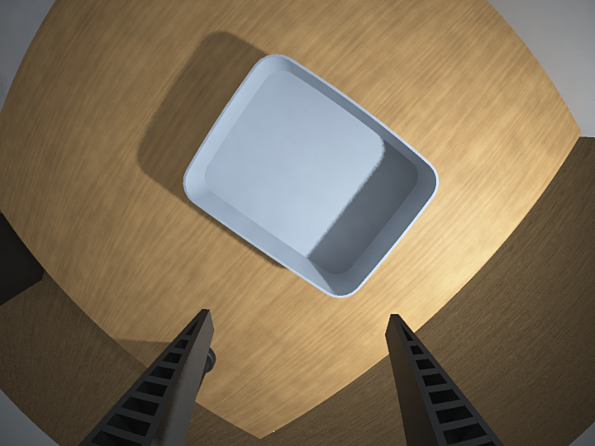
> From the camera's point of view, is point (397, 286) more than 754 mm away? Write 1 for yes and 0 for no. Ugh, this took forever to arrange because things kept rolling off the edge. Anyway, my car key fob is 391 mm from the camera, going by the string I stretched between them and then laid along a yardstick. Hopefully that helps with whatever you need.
0
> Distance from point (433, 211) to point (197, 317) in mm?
457 mm
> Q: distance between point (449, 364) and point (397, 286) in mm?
1231 mm
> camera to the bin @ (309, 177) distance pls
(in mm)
483 mm
